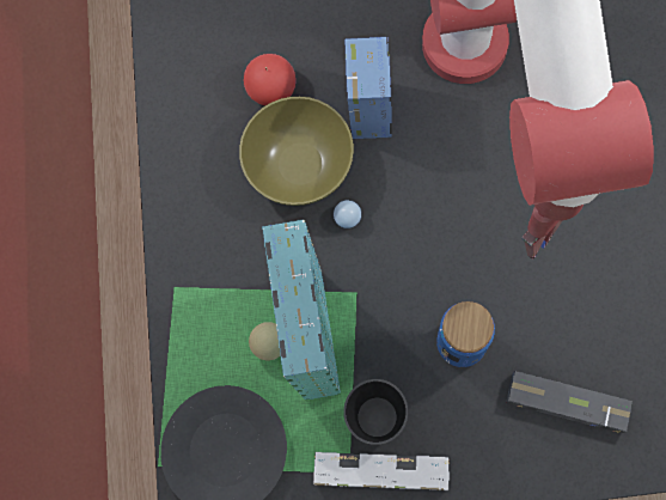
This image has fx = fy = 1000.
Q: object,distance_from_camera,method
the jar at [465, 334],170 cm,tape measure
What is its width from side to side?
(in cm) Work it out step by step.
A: Depth ~ 170.0 cm, as given
Edge pixels: (441, 322), (488, 346)
Apparent size = sqrt((488 - 441)**2 + (346 - 322)**2) = 53 px
True size = depth * apparent size / focal length = 170.0 * 53 / 1000 = 9.0 cm
